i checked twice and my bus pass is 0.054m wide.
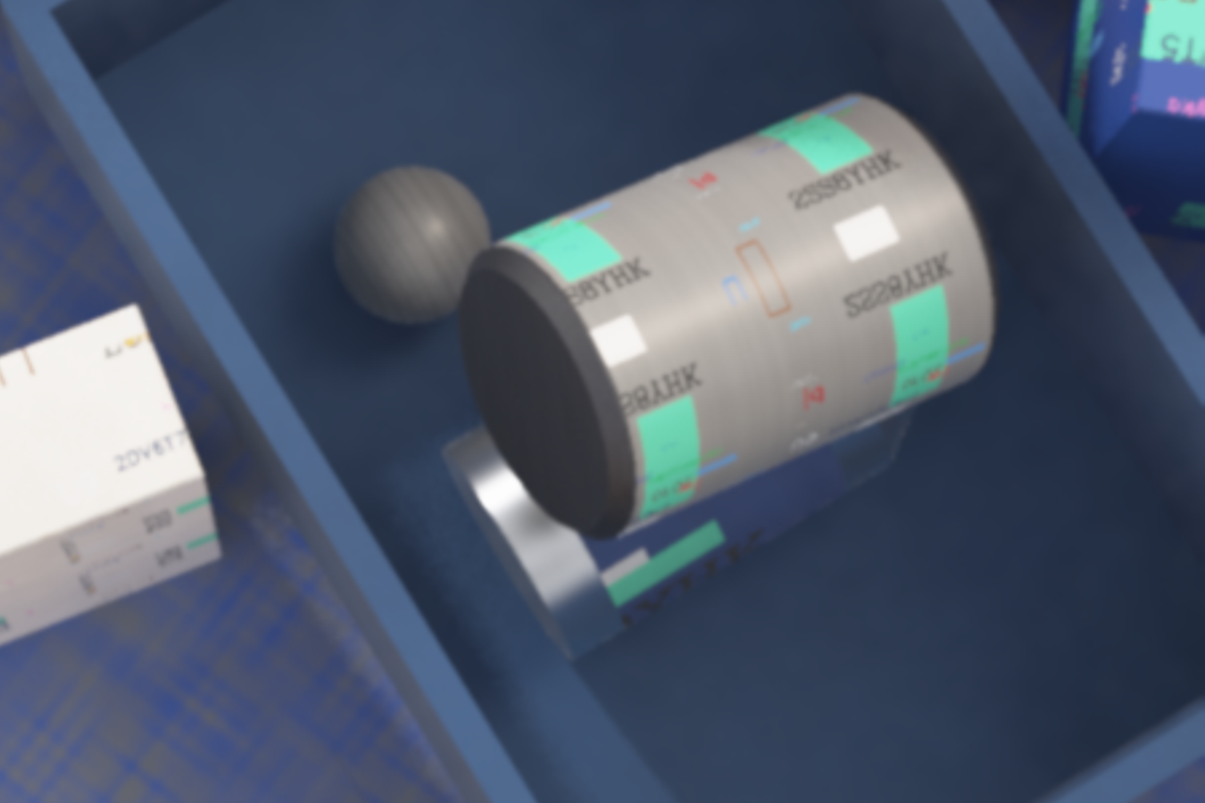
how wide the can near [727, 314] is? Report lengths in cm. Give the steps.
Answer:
Depth ≈ 130.7 cm
Endpoints: (669, 172), (790, 455)
Apparent size = sqrt((790 - 669)^2 + (455 - 172)^2) = 308 px
Focal length ≈ 5590 px
True size = depth * apparent size / focal length = 130.7 * 308 / 5590 = 7.2 cm
